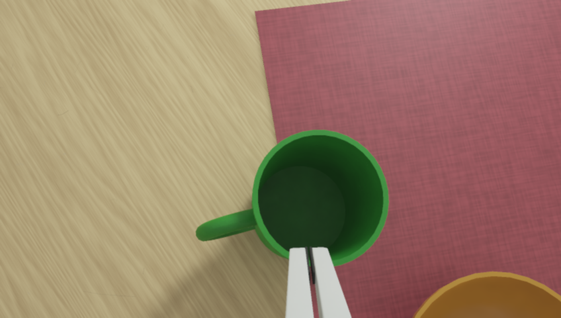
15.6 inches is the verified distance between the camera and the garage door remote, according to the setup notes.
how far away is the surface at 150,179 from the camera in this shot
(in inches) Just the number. 12.6
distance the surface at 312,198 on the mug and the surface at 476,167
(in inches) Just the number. 5.4
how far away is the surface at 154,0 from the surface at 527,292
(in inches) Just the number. 14.2
